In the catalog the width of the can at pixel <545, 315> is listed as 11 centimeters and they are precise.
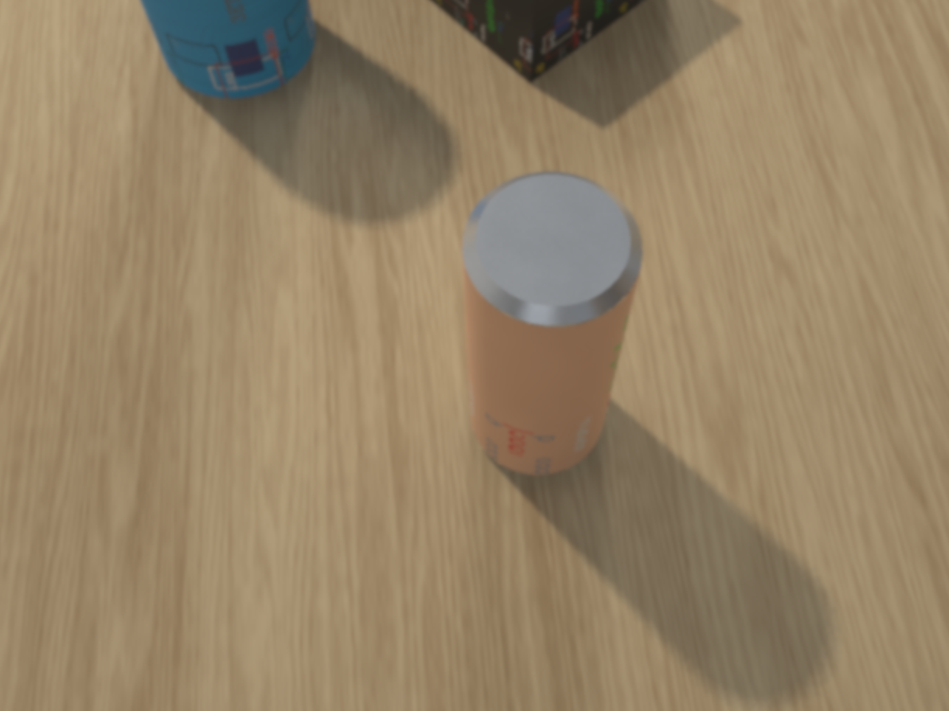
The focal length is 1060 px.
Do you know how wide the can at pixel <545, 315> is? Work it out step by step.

Physical size ≈ 11.0 cm (your figure)
Answer: 11.0 cm
